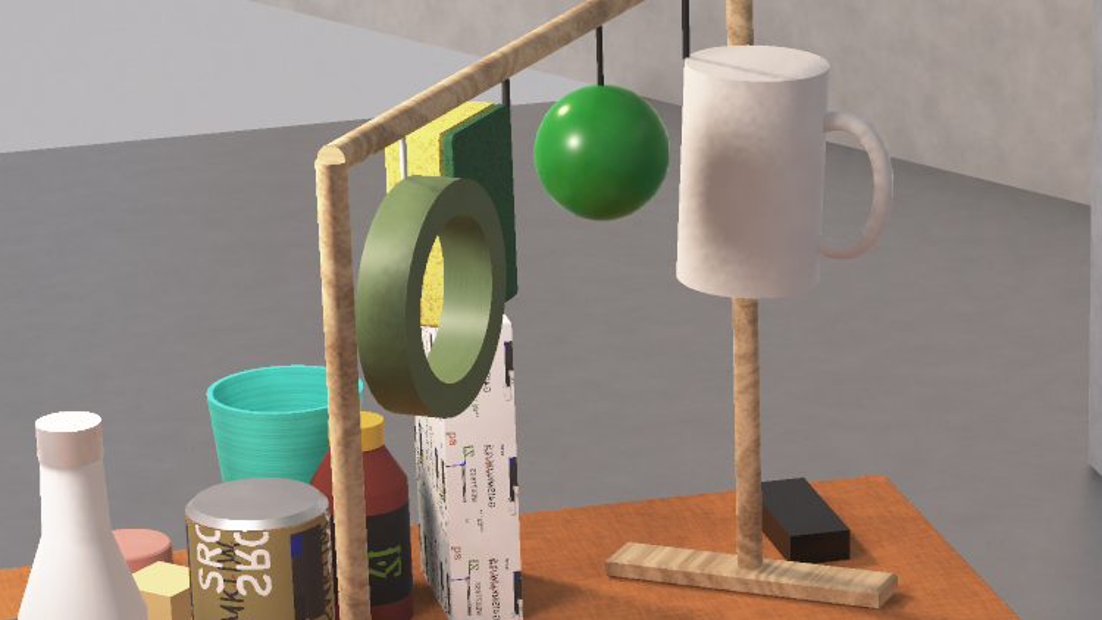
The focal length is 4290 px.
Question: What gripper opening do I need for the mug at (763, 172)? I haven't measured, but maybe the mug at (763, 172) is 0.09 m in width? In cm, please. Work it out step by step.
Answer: Depth ≈ 218.2 cm
Edges: (680, 169), (891, 177)
Size in pixels = √((891 − 680)² + (177 − 169)²) = 211 px
Physical size = depth × size in pixels ÷ focal length = 218.2 × 211 ÷ 4290 = 10.7 cm
